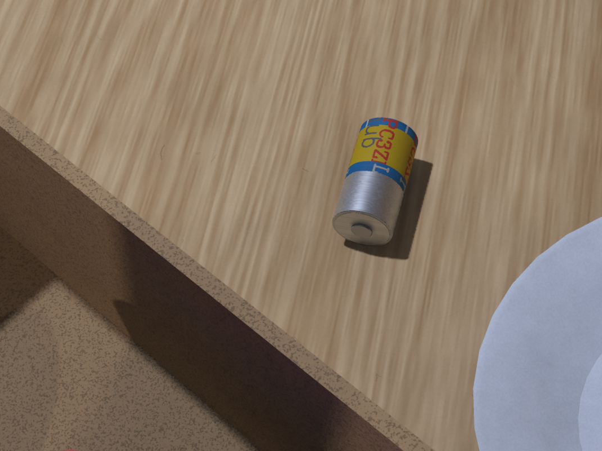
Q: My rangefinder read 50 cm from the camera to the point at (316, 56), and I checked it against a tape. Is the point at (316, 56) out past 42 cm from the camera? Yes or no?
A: yes
